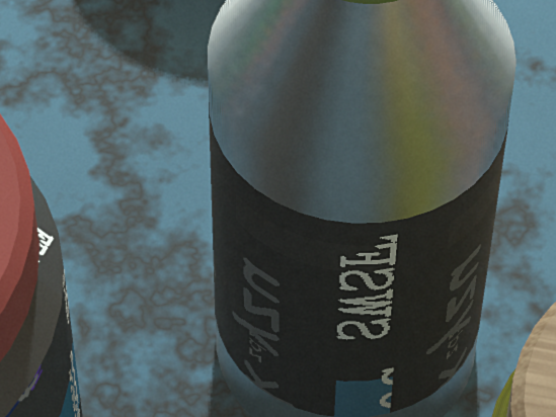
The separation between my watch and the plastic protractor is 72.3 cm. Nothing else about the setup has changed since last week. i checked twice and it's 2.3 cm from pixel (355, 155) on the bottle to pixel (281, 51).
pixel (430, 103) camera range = 38.9 cm
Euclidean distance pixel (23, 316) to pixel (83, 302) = 16.3 cm
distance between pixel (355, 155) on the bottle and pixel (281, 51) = 2.3 cm
